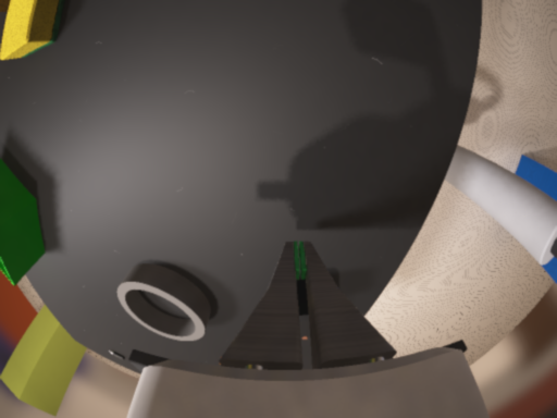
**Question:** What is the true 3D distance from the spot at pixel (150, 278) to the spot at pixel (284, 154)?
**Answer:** Approx. 5.7 in.

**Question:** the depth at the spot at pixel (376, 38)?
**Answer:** Approx. 3.4 in.

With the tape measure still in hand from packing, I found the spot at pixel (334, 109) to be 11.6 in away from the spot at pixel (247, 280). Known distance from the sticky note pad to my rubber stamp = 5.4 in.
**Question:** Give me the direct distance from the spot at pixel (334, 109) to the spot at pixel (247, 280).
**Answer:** 11.6 in.

